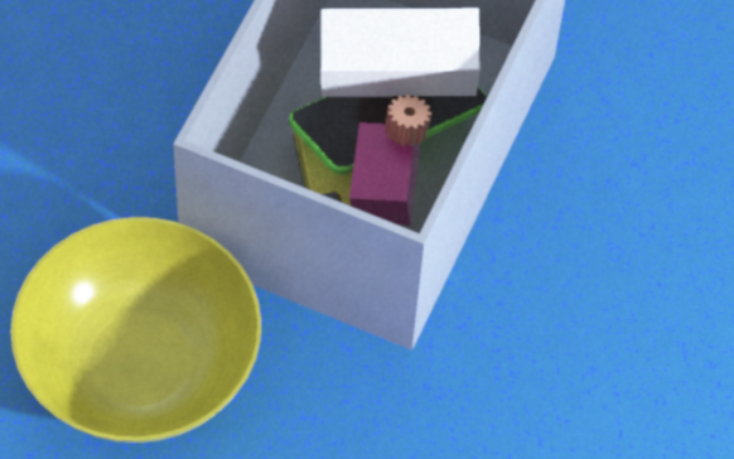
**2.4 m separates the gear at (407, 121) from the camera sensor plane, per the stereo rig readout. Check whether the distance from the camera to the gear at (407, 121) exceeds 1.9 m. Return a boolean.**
True

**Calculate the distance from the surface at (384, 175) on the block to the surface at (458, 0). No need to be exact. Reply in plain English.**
It comes to 0.3 m.

